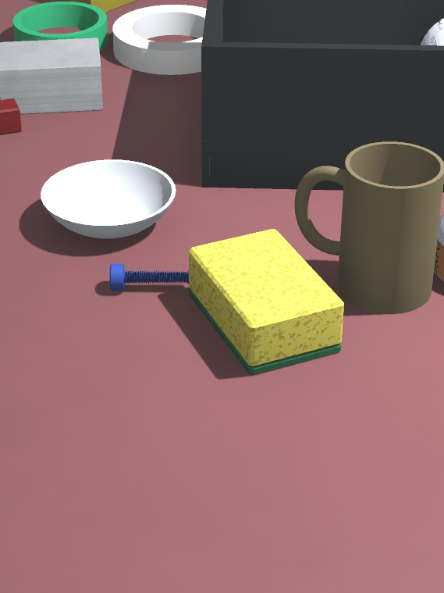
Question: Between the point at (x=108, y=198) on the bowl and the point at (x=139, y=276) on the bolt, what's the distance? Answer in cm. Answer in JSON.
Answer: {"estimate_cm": 13}

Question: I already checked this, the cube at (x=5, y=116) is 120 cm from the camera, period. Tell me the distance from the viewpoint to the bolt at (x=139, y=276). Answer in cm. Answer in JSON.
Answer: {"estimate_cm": 99}

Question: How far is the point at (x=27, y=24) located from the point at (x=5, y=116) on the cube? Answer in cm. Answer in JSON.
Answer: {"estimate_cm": 23}

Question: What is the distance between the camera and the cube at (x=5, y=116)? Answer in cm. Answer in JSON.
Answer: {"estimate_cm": 120}

